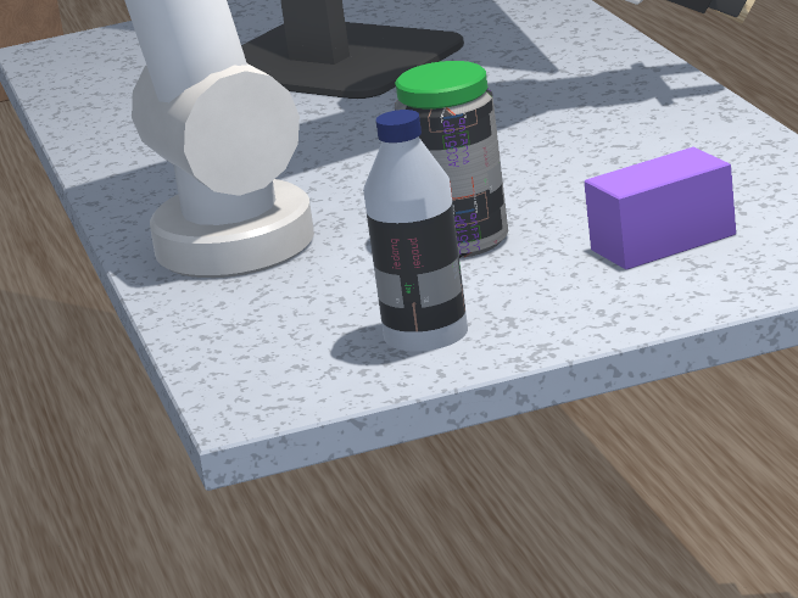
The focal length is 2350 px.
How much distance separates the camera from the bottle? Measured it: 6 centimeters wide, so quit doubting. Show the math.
Physical span ≈ 6.0 cm (as stated)
Opposite edges: (369, 236), (455, 224)
Apparent span = sqrt((455 - 369)^2 + (236 - 224)^2) = 87 px
Depth = focal length * physical span / apparent span = 2350 * 6.0 / 87 = 162.1 cm
